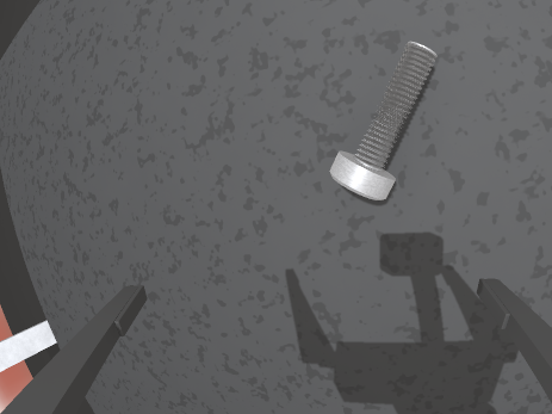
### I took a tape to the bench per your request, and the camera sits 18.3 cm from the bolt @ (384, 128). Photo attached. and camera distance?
18.3 cm.

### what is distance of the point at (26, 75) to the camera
Around 37.2 cm.

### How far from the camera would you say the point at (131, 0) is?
Around 27.5 cm.

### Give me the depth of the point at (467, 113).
Around 18.2 cm.

